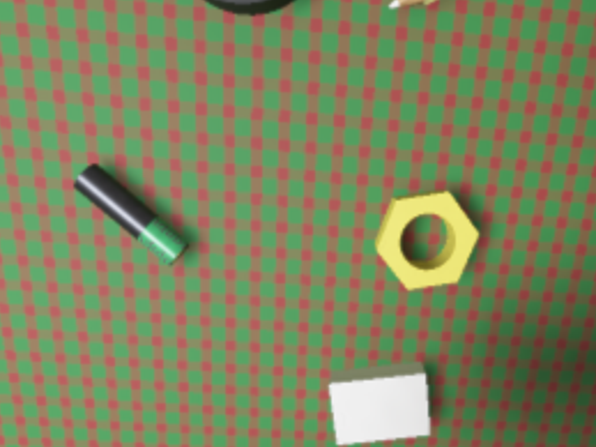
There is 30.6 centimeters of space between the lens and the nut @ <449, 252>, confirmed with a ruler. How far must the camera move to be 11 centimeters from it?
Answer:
19.6 centimeters.
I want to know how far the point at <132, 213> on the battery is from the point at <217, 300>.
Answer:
About 6.7 centimeters.
